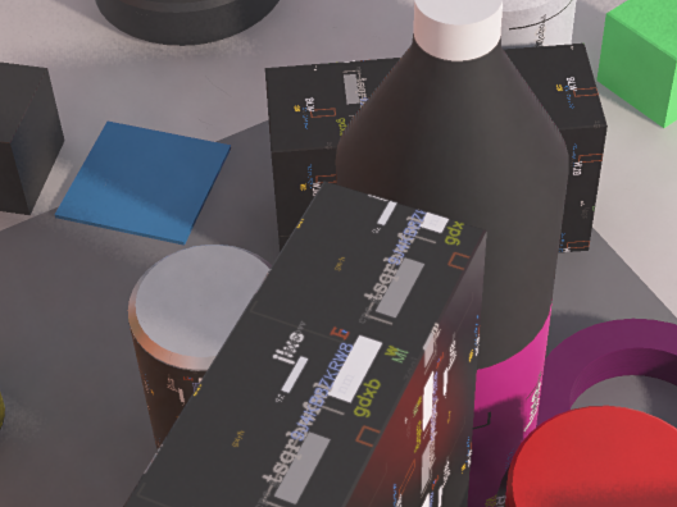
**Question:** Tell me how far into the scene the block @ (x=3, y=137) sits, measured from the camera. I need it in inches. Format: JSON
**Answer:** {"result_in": 32.8}

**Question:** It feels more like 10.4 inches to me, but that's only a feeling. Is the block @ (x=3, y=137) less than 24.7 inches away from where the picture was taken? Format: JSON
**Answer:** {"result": false}

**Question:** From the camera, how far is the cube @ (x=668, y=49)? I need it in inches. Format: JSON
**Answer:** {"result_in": 34.2}

